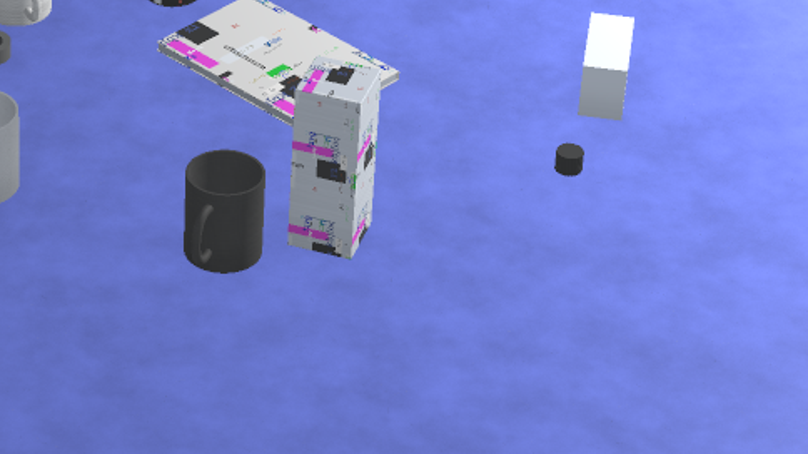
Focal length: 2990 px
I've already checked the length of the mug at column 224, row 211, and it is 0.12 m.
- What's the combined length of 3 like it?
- 0.36 m
